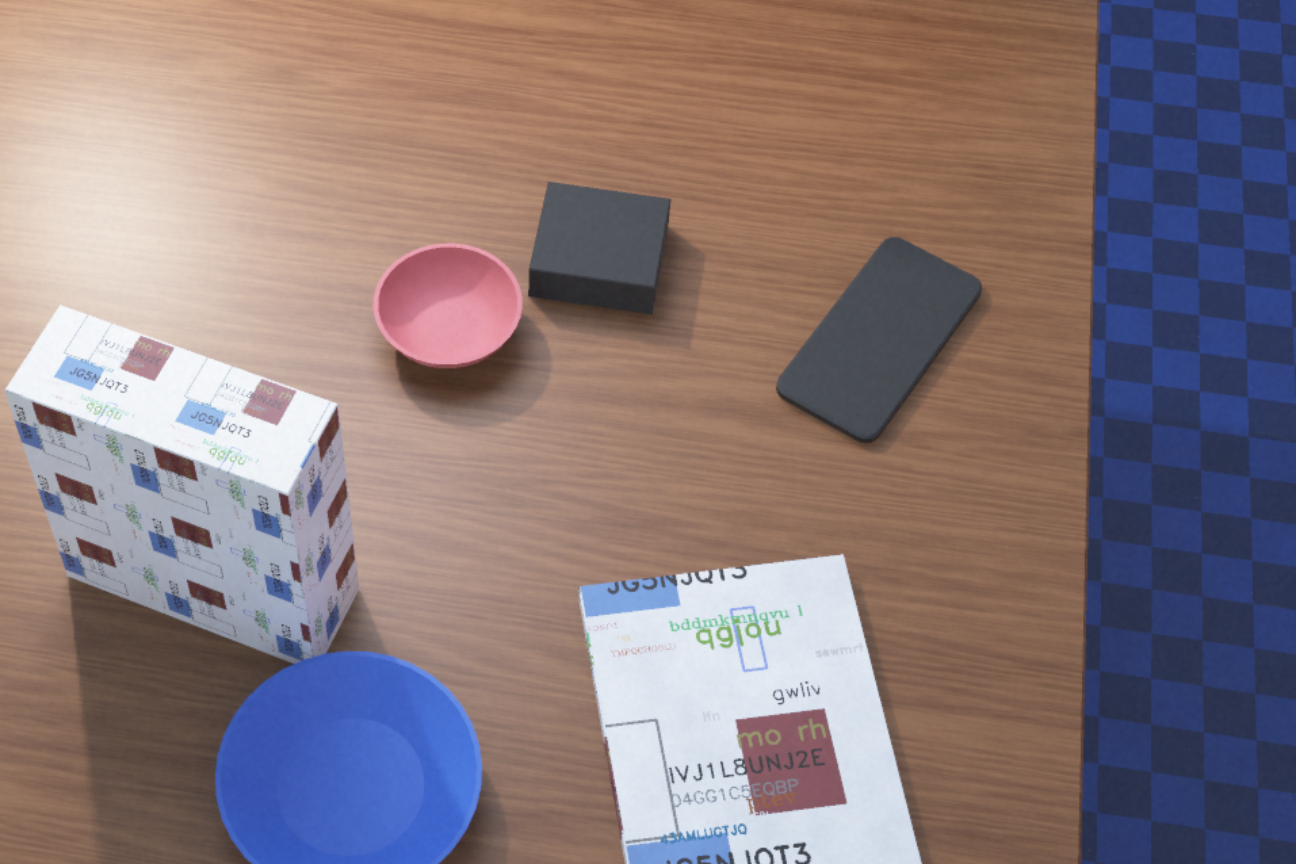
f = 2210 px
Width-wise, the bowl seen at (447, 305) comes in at 0.093 meters.
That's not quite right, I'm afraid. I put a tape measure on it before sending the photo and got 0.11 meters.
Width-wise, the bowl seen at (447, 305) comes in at 0.11 meters.
